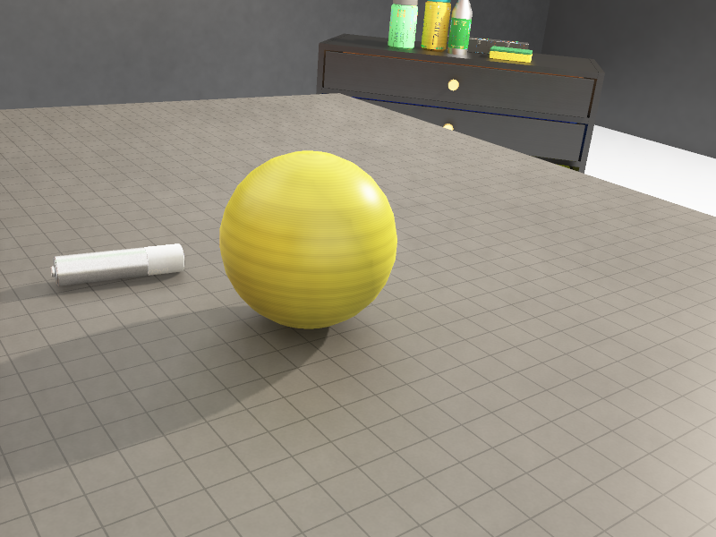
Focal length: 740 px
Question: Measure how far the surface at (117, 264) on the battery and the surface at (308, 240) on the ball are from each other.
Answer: 8.7 centimetres.

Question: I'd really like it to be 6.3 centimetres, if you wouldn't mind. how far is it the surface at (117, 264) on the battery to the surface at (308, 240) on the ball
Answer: 8.7 centimetres.

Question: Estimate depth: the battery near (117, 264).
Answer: 26 centimetres.

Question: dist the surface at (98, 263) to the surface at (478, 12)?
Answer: 415.1 centimetres.

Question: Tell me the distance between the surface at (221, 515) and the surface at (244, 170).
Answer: 27 centimetres.

